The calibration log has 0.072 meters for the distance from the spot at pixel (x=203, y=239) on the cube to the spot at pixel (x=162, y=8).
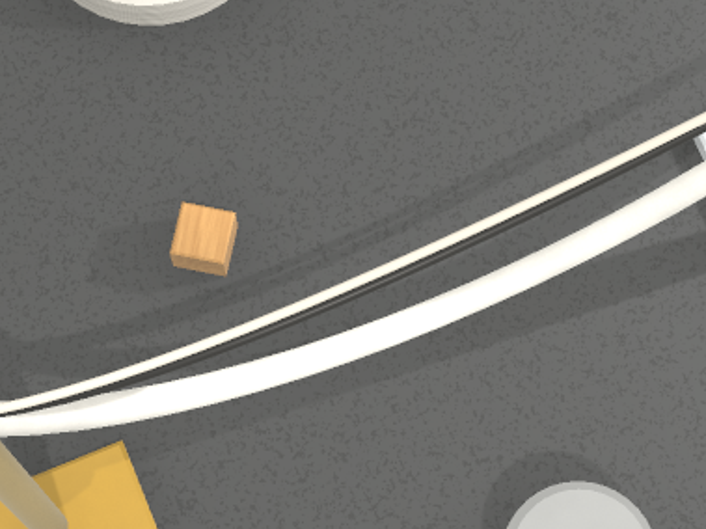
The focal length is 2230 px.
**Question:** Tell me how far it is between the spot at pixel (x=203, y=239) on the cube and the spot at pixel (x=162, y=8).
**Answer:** 0.072 meters

